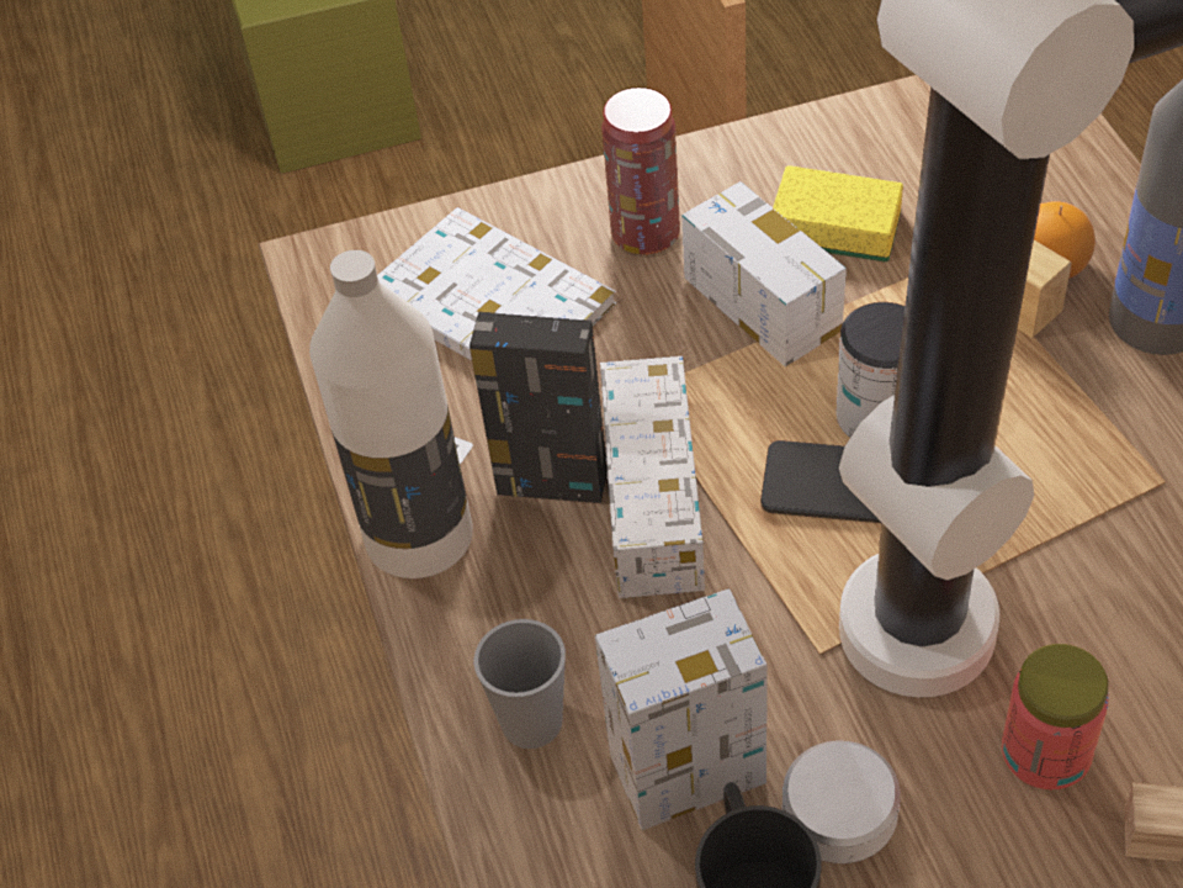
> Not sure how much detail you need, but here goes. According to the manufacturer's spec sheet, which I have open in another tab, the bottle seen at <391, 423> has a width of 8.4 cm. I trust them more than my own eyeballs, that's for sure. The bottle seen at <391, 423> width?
8.4 cm
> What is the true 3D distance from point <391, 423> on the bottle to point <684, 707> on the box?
30.4 cm
